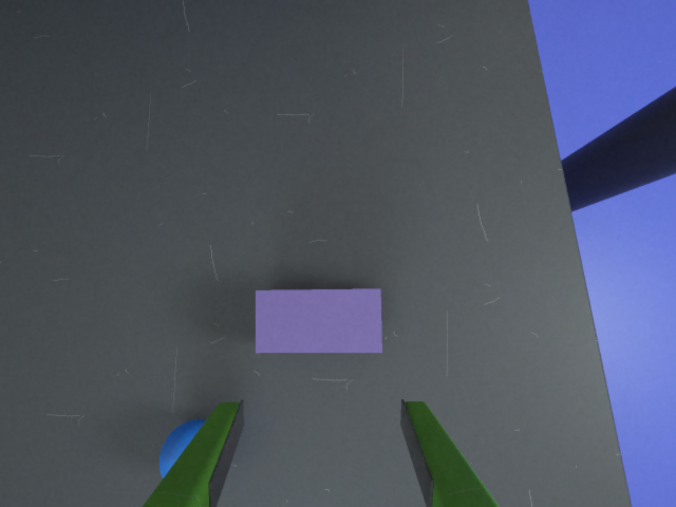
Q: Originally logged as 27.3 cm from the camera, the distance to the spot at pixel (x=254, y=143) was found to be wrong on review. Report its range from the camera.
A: Roughly 29.4 cm.
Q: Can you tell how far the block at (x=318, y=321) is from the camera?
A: Roughly 23.9 cm.
